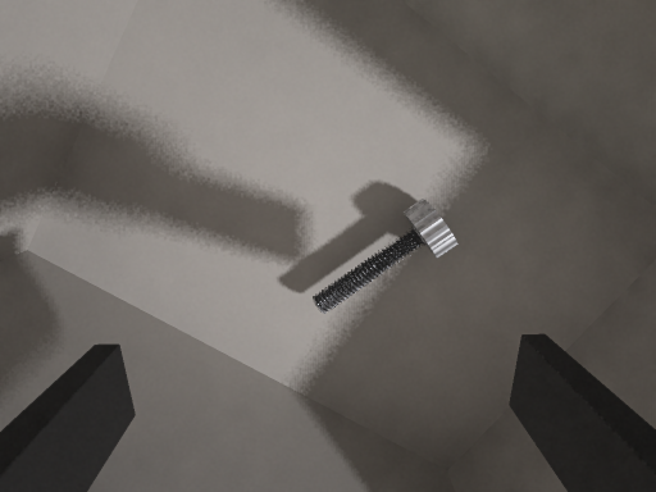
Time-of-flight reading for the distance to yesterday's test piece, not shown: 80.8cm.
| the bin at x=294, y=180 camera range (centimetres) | 12.6 |
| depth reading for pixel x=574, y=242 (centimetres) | 13.5 |
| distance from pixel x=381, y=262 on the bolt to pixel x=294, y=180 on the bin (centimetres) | 4.1 |
